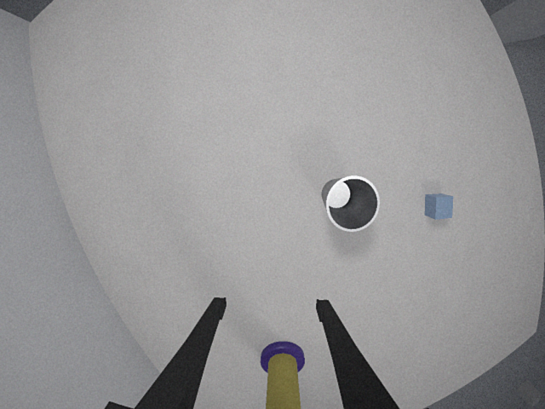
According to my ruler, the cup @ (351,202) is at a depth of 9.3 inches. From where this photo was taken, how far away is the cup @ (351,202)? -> 9.3 inches.
